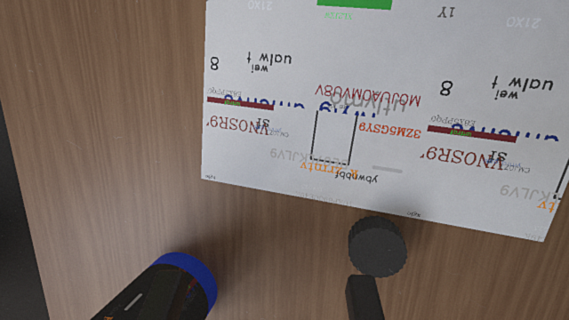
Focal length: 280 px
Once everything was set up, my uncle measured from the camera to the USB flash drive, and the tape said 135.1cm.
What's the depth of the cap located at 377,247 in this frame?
Its depth is about 16.2cm.
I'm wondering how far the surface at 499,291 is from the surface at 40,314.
Around 250.6cm, point to point.
